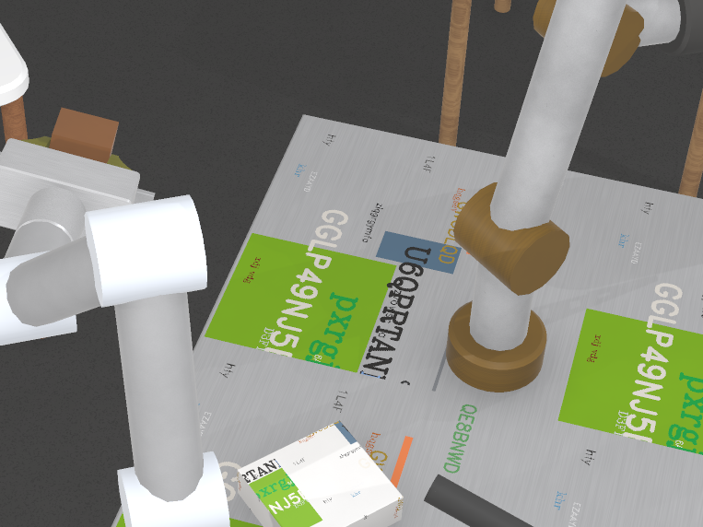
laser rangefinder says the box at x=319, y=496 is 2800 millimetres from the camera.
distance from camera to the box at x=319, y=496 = 2800 millimetres
